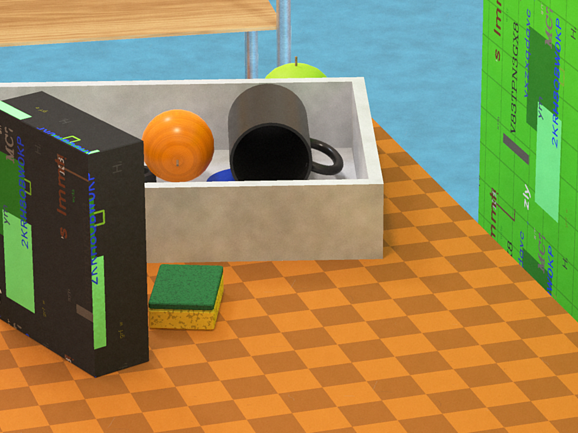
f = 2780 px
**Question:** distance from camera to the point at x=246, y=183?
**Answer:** about 2.56 metres

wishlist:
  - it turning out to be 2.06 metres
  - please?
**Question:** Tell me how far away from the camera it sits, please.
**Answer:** about 2.56 metres

